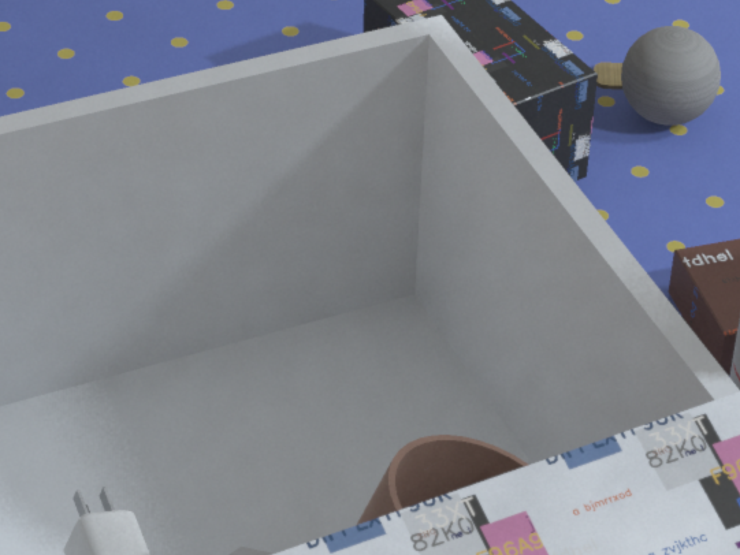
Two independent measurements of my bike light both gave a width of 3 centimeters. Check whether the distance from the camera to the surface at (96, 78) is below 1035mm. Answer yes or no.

No.

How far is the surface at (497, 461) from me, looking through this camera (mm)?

1065mm.

